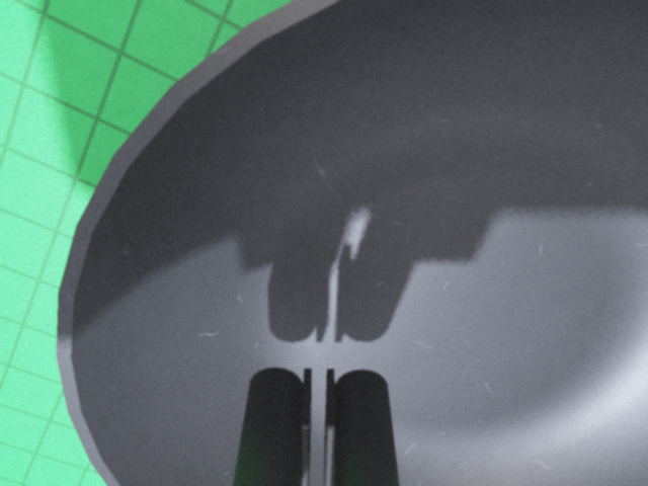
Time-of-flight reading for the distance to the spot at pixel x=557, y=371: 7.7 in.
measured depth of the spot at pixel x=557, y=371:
7.7 in
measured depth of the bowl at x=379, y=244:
6.7 in
